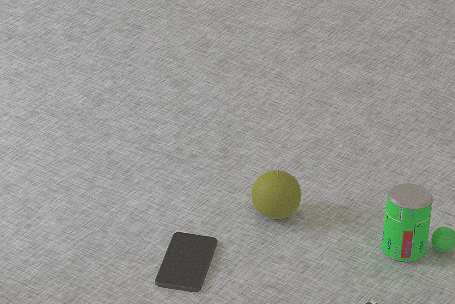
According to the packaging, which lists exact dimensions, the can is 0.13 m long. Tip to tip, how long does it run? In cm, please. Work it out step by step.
Physical span ≈ 13.0 cm (your figure)
Answer: 13.0 cm
